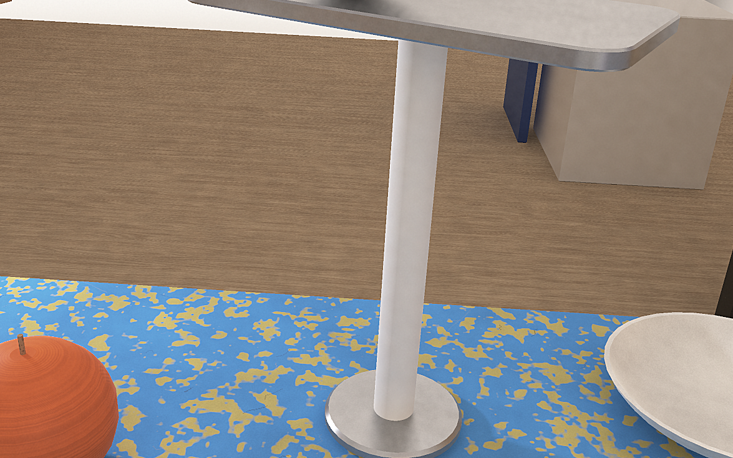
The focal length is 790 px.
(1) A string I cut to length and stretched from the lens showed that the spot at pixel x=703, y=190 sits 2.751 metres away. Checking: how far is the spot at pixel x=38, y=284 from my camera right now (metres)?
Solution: roughly 0.565 metres
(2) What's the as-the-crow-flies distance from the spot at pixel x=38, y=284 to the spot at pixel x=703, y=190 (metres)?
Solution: roughly 2.603 metres
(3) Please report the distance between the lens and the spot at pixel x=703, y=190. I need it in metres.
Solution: 2.751 metres
